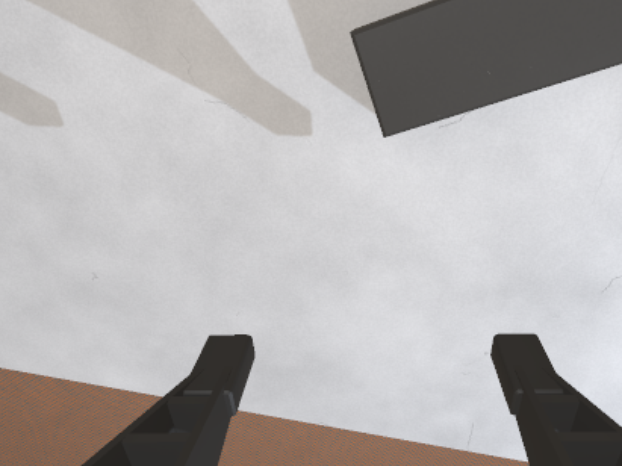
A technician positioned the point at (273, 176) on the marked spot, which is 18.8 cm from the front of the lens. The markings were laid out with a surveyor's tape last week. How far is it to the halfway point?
9.4 cm
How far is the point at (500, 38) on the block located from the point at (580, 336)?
about 15.9 cm
